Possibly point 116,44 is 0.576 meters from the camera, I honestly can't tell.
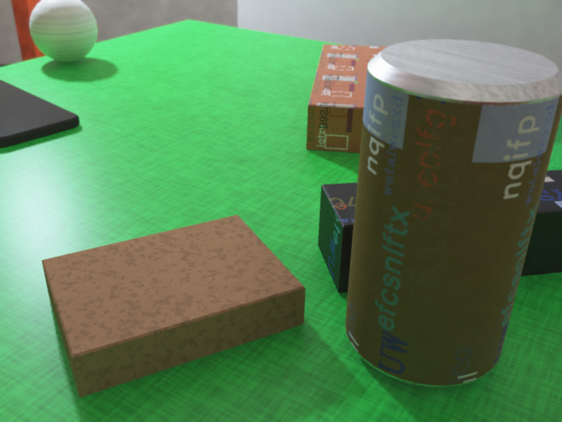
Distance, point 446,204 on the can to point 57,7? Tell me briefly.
Straight-line distance, point 446,204 on the can to point 57,7: 0.527 meters.
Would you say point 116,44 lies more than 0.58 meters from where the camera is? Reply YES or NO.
YES.
